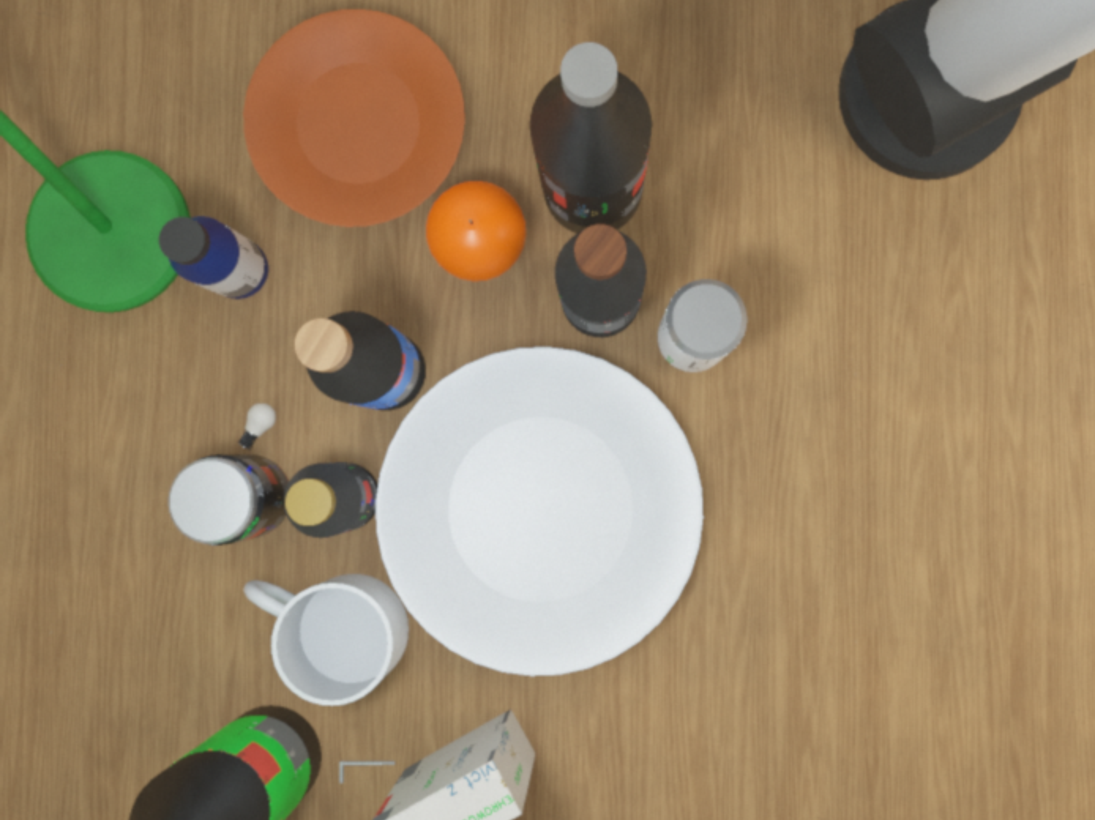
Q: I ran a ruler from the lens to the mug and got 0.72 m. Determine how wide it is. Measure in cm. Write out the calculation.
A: Distance from the camera = 72.0 cm (as stated)
Endpoints: (272, 644), (407, 635)
Span in the image = √((407 − 272)² + (644 − 635)²) = 135 px
Focal length ≈ 1310 px
True span = distance from the camera × span in the image / focal length = 72.0 × 135 / 1310 = 7.4 cm
